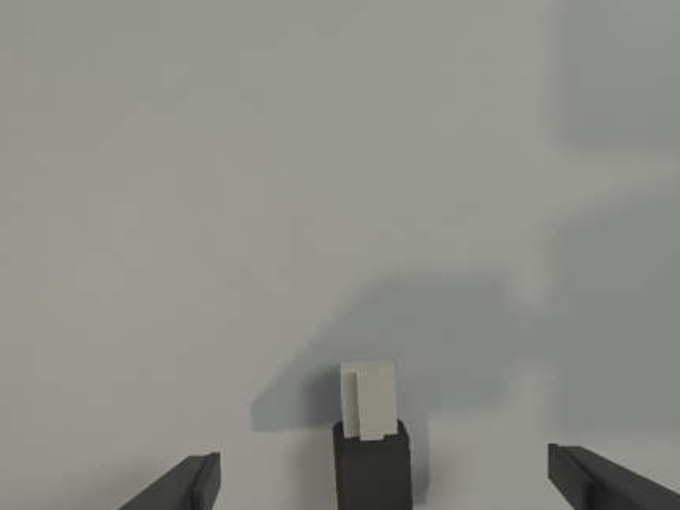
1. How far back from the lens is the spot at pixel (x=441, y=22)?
4.7 in
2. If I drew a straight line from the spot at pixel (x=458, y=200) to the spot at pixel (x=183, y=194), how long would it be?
2.5 in
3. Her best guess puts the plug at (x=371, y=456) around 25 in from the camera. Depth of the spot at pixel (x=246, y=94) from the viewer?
4.7 in
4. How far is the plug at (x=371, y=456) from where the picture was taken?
4.5 in
